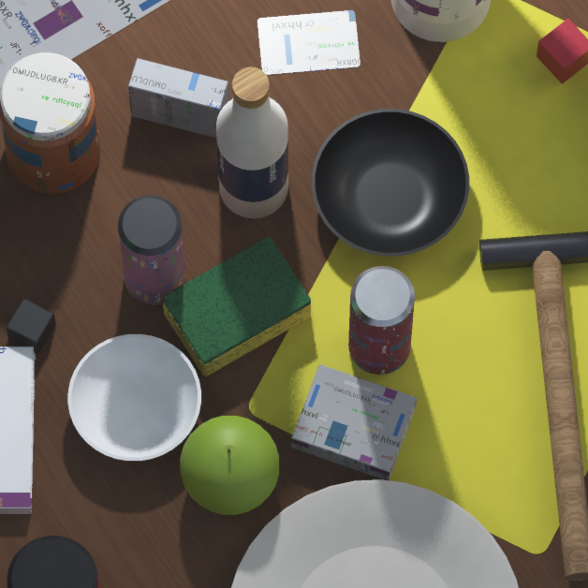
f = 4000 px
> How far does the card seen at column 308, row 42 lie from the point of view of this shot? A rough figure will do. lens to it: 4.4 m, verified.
4.4 m
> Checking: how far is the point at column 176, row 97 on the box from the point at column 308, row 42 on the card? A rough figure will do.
0.2 m
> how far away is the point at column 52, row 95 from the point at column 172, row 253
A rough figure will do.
0.2 m
